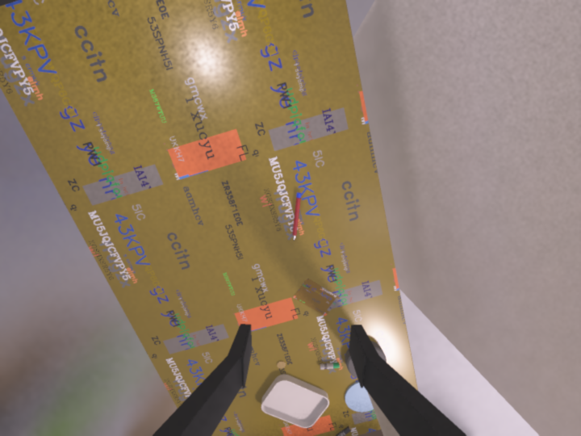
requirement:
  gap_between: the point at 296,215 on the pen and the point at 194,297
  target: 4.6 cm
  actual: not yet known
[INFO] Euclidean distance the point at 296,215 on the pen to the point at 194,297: 27.2 cm
